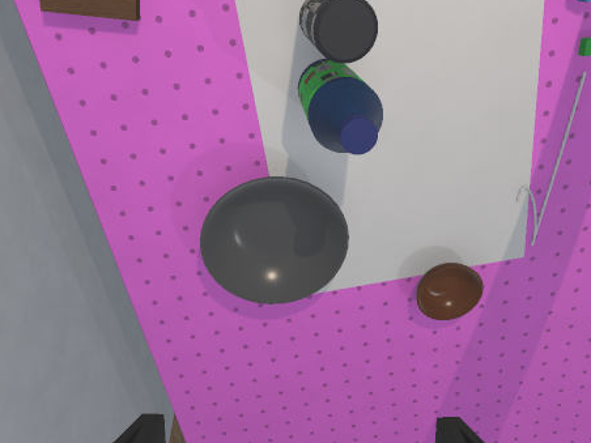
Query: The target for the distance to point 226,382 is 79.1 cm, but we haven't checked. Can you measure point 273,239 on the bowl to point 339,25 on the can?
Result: 30.8 cm
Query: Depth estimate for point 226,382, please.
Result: 71.7 cm
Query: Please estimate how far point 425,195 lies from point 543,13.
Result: 24.1 cm
